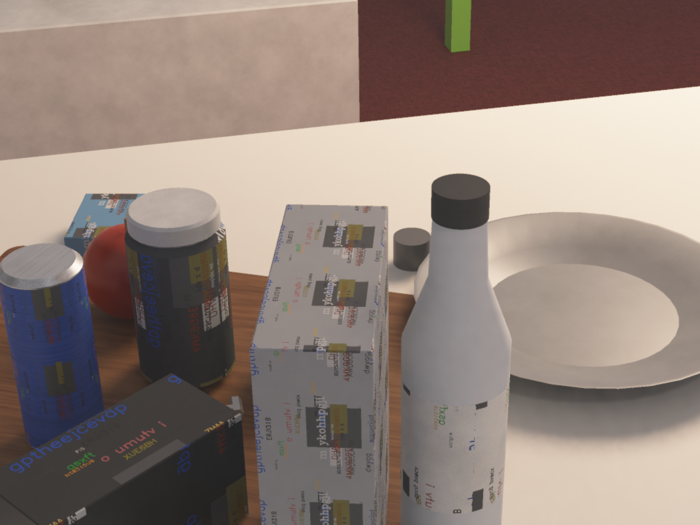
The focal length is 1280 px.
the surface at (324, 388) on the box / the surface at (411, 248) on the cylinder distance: 439 millimetres.
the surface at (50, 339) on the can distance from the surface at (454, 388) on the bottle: 264 millimetres.
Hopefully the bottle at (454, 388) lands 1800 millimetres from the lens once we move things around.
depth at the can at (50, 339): 787 millimetres.
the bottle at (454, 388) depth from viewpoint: 678 millimetres.
